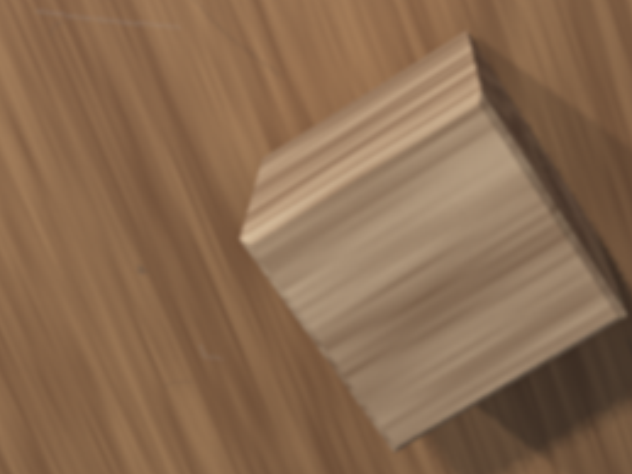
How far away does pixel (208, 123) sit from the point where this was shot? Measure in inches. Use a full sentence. The distance between the lens and pixel (208, 123) is 11 in.
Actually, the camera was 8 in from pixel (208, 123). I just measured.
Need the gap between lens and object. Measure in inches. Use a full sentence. The distance from the camera to pixel (208, 123) is 8 in.
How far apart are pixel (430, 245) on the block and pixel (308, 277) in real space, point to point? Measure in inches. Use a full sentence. Between pixel (430, 245) on the block and pixel (308, 277), the distance is 0.6 in.
